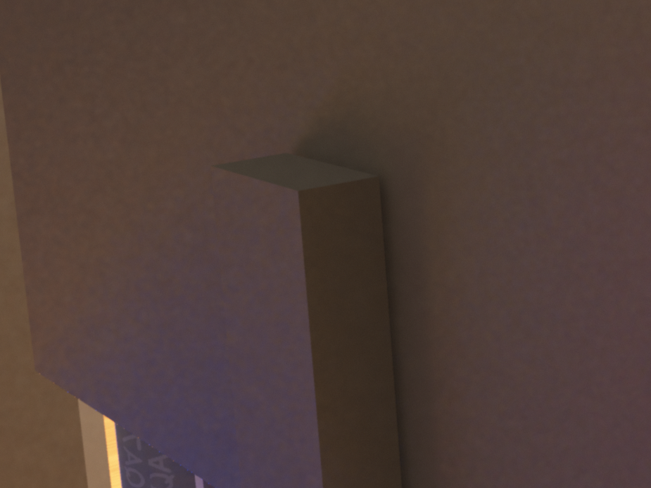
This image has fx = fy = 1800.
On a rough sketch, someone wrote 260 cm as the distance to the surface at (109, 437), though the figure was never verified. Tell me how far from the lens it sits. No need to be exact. 310 cm
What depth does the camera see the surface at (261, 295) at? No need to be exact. 51 cm
